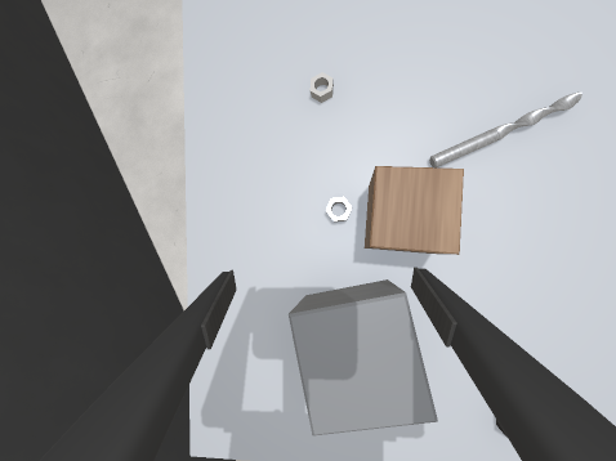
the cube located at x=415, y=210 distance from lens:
5.2 in
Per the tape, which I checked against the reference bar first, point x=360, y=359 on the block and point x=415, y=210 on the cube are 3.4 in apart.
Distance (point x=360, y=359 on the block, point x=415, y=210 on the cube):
3.4 in
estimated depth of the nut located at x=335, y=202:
7.7 in
